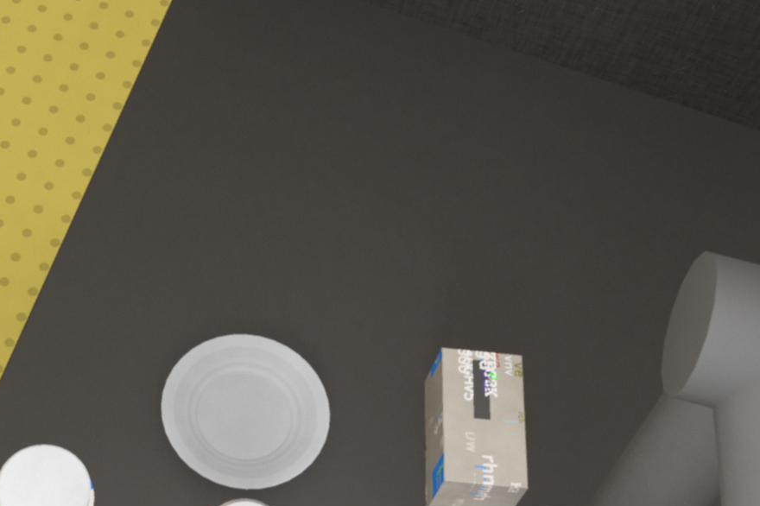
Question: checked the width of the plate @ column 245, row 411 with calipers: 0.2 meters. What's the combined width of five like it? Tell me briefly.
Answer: That would be 1 meter.

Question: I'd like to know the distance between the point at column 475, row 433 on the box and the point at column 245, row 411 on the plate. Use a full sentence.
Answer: In the real scene, the point at column 475, row 433 on the box and the point at column 245, row 411 on the plate are separated by 0.28 meters, point to point.

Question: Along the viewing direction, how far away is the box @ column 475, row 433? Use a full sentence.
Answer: The box @ column 475, row 433 is at a depth of 1.84 meters.

